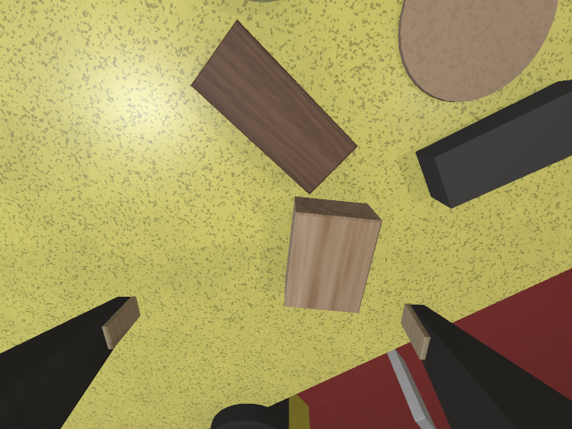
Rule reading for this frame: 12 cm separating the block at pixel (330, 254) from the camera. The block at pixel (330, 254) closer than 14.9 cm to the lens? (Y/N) Y
